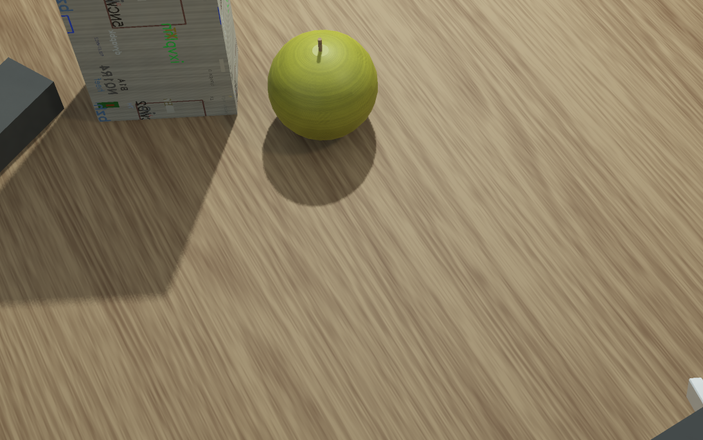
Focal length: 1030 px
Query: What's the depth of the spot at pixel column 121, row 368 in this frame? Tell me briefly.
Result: Roughly 606 mm.
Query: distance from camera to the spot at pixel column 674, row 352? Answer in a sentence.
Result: The depth is 606 mm.
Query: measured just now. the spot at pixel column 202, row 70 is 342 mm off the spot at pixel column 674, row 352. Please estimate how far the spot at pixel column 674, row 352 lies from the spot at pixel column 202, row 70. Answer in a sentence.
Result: It's 342 mm, as stated.
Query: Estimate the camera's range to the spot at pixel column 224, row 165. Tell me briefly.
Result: Depth: 688 mm.
